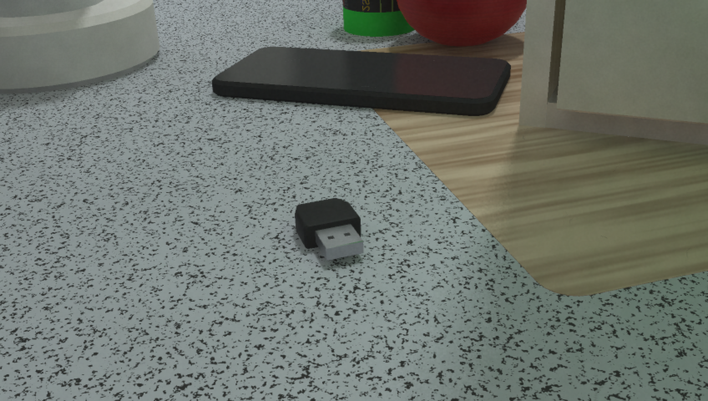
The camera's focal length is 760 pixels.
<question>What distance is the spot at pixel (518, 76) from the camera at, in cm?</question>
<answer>39.1</answer>
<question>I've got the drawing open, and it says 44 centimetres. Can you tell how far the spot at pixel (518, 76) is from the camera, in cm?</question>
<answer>44</answer>
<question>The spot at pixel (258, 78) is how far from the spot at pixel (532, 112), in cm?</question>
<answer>15.4</answer>
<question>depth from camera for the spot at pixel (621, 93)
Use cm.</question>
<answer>33.2</answer>
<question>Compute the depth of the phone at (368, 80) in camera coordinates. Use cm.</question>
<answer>41.3</answer>
